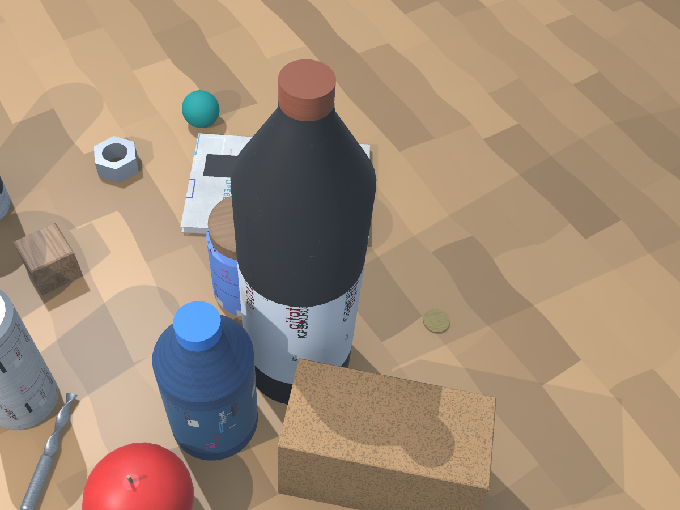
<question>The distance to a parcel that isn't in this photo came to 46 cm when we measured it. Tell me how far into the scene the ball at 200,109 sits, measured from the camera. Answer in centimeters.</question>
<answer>76.7 centimeters.</answer>
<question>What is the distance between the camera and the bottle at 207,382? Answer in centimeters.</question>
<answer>50.2 centimeters.</answer>
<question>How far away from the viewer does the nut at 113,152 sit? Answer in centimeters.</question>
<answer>75.8 centimeters.</answer>
